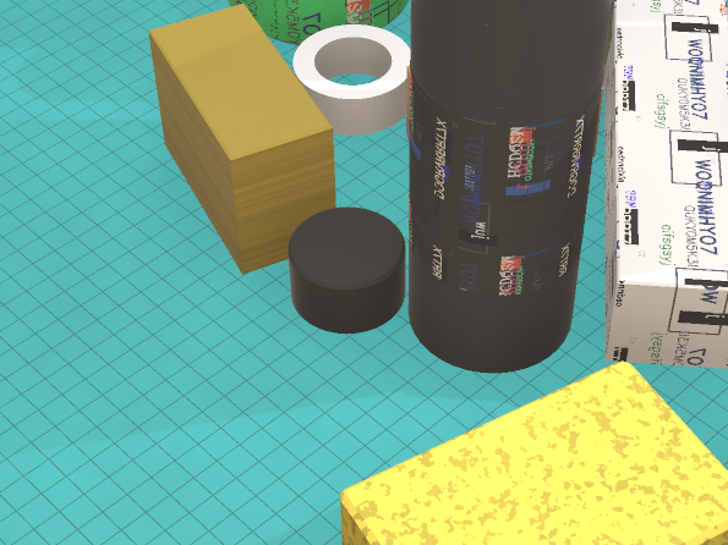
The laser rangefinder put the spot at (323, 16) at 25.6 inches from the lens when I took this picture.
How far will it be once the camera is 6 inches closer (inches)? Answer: 19.6 inches
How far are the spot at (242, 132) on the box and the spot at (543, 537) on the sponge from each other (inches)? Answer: 7.3 inches
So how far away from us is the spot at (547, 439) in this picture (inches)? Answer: 18.6 inches
